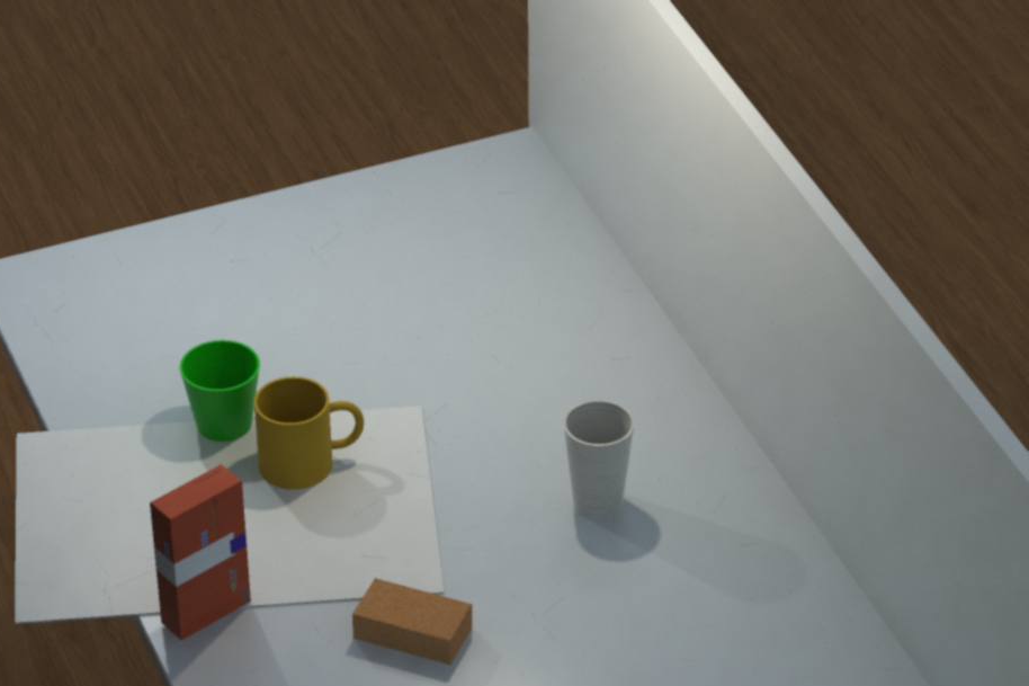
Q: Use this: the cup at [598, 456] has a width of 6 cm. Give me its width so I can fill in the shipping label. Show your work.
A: Physical size ≈ 6.0 cm (your figure)
So the width is 6.0 cm.
